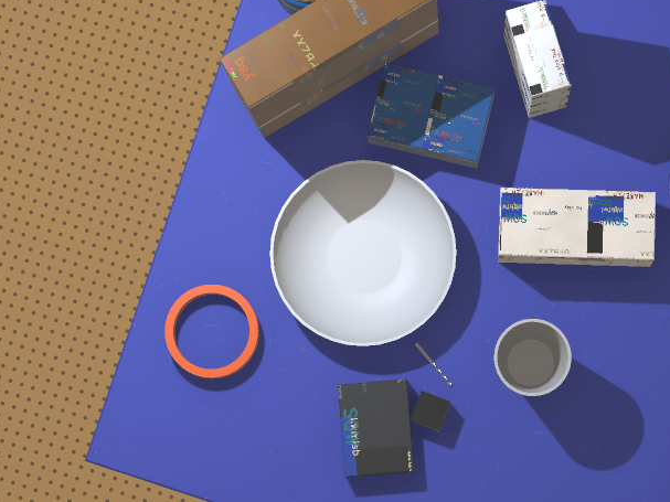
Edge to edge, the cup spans 0.08 metres.
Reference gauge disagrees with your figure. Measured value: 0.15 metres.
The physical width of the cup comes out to 0.15 metres.
